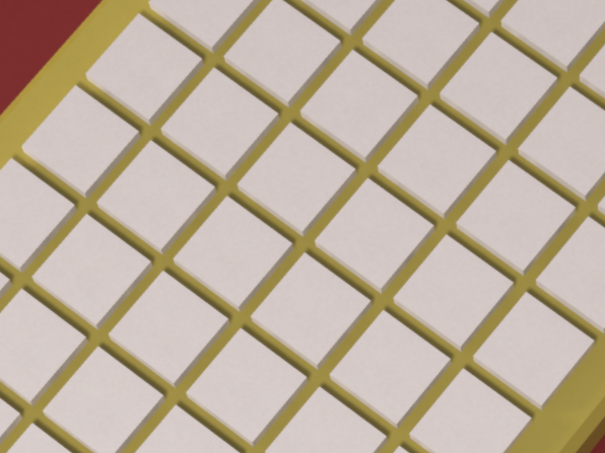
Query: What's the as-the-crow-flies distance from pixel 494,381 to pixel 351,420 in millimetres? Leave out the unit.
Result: 28
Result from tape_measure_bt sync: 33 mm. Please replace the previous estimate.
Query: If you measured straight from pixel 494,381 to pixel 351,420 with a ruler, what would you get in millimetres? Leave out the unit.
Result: 33
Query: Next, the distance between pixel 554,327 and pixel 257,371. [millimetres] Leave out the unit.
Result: 66
